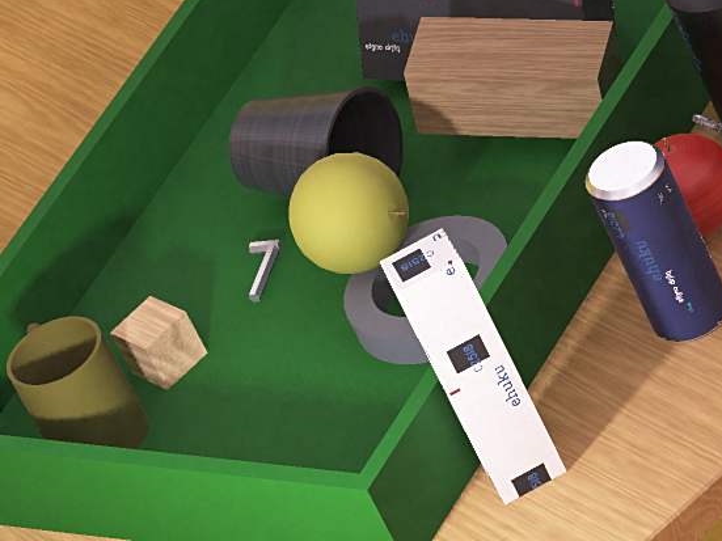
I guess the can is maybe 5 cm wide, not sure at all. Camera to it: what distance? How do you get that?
True span ≈ 5.2 cm
Edges: (620, 260), (694, 224)
Span in the image = √((694 - 620)² + (260 - 224)²) = 82 px
Focal length ≈ 6000 px
Depth = focal length · true span / span in the image = 6000 · 5.2 / 82 = 380.5 cm
